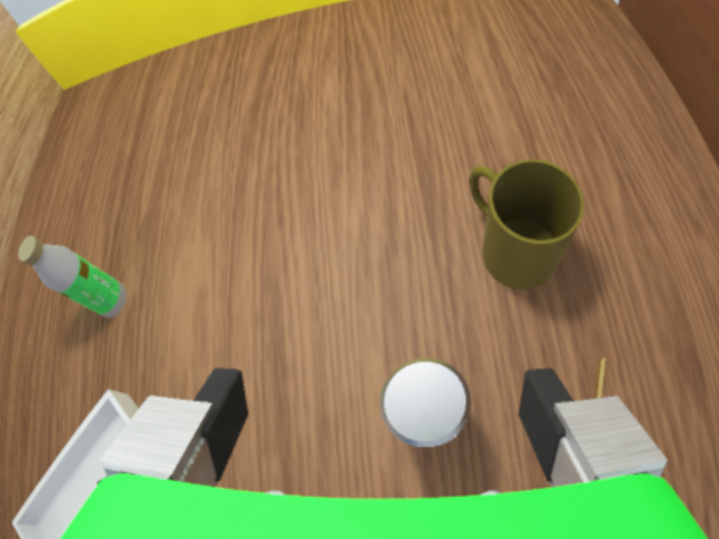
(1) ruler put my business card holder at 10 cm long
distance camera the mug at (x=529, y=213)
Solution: 46 cm.
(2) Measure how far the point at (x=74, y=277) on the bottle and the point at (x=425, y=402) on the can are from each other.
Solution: 40 cm.
